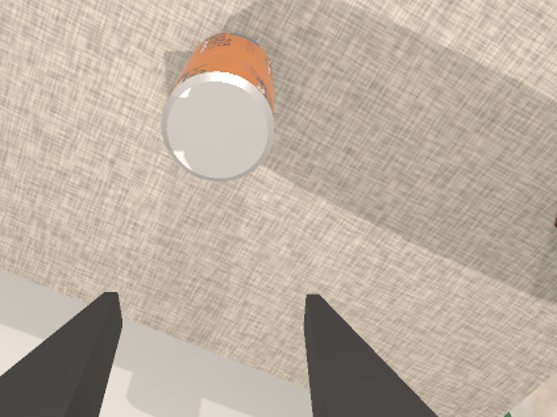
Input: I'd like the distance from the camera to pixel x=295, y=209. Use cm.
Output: 46.1 cm.
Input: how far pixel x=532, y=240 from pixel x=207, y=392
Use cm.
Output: 41.4 cm.
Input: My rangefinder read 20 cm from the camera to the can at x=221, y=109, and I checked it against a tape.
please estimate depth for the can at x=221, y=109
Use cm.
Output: 20 cm.
